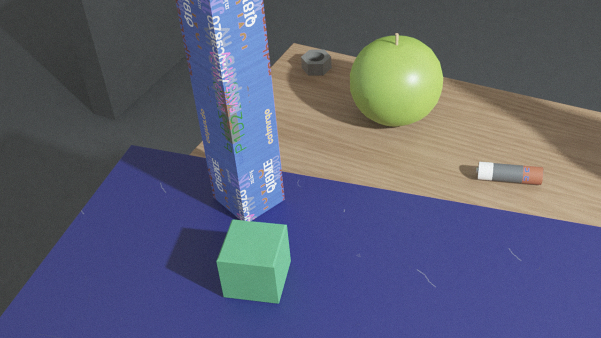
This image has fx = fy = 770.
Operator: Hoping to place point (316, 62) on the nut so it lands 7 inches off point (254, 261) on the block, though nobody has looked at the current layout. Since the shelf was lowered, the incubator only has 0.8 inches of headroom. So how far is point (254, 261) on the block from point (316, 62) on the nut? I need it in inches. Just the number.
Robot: 11.1
